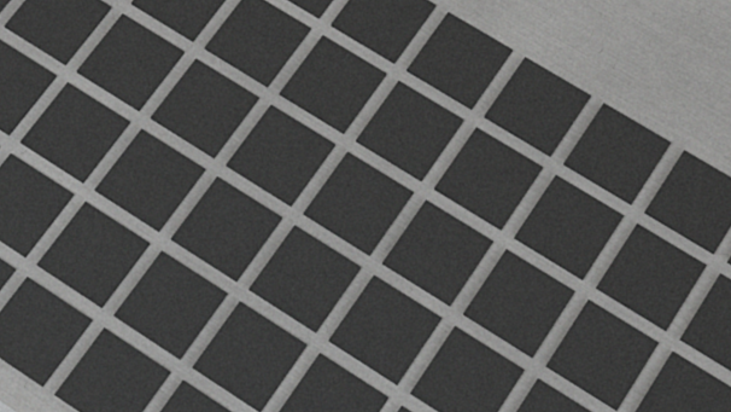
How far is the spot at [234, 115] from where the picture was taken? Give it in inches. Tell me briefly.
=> Around 14.3 in.
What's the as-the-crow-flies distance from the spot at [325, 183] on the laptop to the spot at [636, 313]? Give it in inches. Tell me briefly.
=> It comes to 2.6 in.
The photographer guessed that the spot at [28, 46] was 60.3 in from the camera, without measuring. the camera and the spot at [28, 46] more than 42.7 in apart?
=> no
